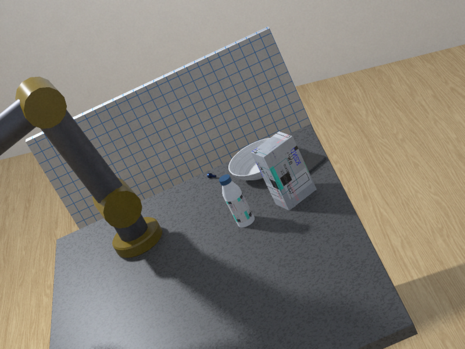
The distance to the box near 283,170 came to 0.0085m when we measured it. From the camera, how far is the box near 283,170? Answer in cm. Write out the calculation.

0.0085m can't be right, so I'll go by the picture.
True span ≈ 10.8 cm
Edges: (264, 180), (303, 161)
Apparent span = sqrt((303 - 264)^2 + (180 - 161)^2) = 43 px
Focal length ≈ 940 px
Distance = focal length * true span / apparent span = 940 * 10.8 / 43 = 236.1 cm
